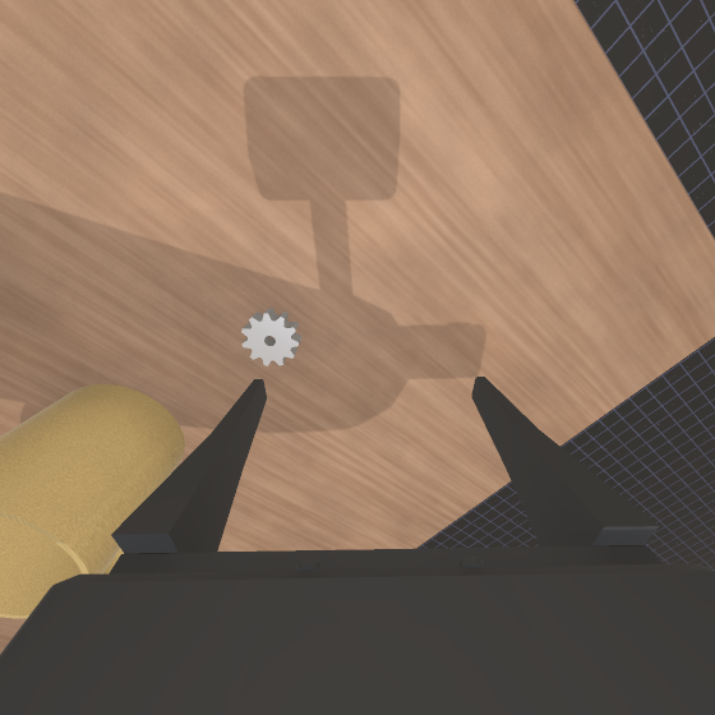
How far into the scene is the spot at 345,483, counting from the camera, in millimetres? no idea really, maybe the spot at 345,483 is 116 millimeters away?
231 millimeters
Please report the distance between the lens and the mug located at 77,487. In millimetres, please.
136 millimeters
